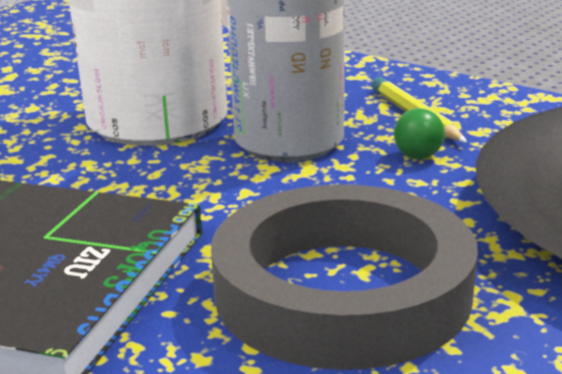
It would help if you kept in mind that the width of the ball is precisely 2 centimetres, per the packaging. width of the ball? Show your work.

Real size = 2.0 cm (from the question)
Answer: 2.0 cm
